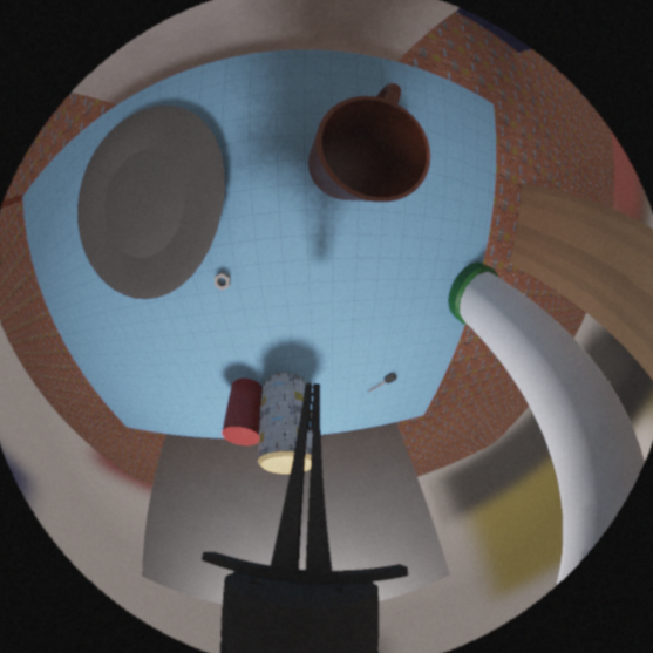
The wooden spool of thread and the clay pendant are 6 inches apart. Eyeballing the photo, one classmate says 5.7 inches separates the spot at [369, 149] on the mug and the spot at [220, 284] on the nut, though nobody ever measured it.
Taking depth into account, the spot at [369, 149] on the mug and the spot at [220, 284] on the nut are 7.8 inches apart.
